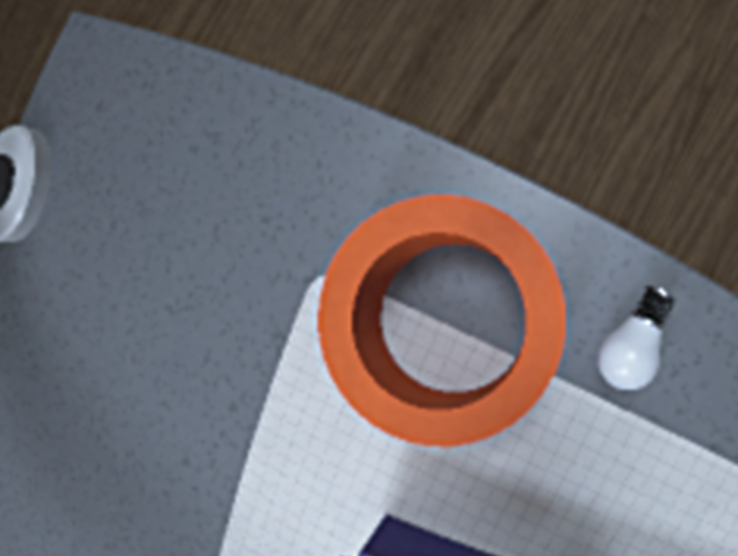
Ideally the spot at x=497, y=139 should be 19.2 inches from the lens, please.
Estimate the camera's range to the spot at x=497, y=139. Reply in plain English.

The distance from the camera to the spot at x=497, y=139 is 44.3 inches.

